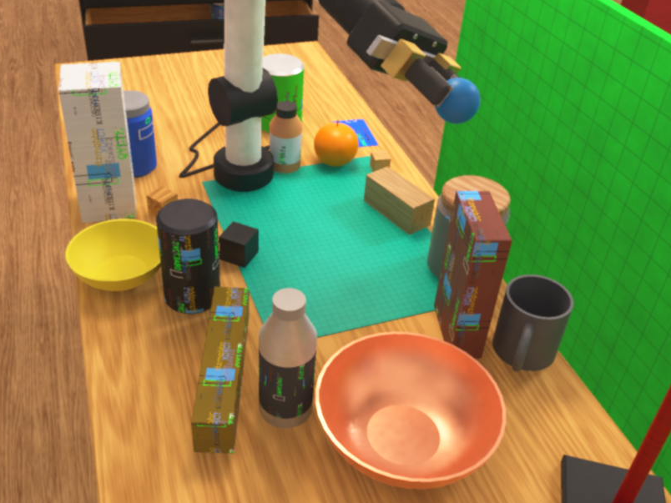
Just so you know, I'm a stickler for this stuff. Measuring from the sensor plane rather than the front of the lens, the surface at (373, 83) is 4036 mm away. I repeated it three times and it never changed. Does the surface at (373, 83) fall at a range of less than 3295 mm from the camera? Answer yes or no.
No.

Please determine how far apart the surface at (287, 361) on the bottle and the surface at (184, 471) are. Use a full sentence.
The straight-line distance between the surface at (287, 361) on the bottle and the surface at (184, 471) is 200 mm.

